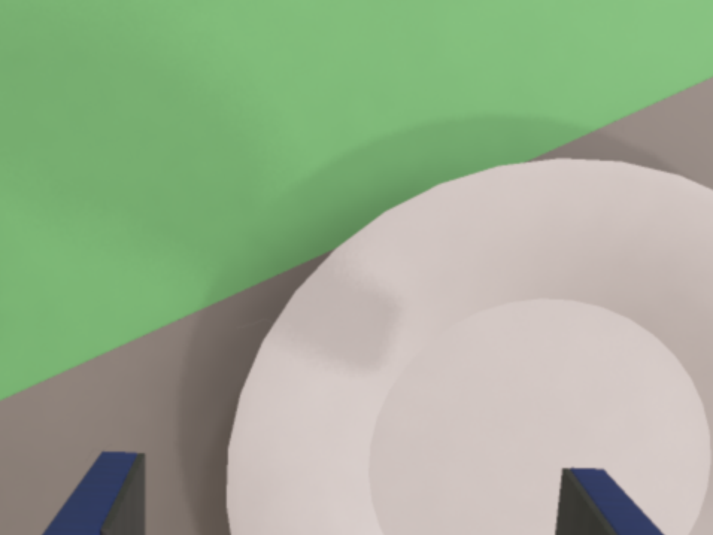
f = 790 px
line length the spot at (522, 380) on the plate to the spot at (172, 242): 8.5 centimetres
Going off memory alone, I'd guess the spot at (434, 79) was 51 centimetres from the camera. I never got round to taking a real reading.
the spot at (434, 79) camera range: 17.4 centimetres
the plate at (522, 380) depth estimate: 18.2 centimetres
